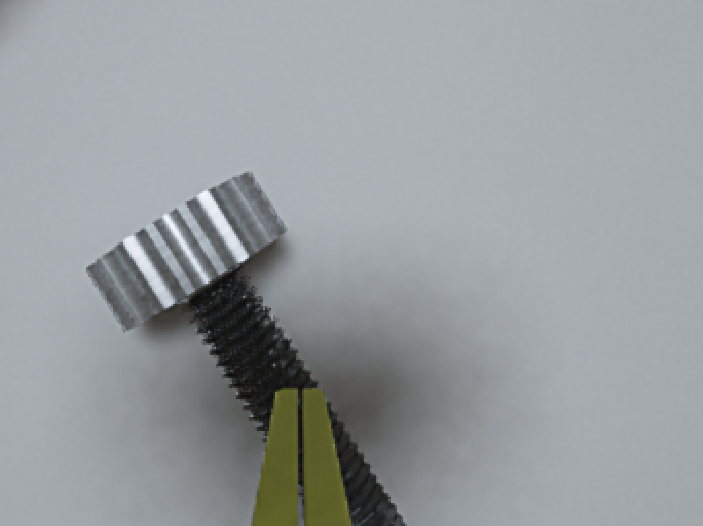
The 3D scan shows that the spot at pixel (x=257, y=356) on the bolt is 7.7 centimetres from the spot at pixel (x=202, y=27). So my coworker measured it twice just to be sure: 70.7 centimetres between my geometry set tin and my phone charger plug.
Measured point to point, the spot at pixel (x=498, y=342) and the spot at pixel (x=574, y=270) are 2.6 centimetres apart.
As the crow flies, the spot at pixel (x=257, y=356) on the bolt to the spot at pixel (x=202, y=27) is 7.7 centimetres.
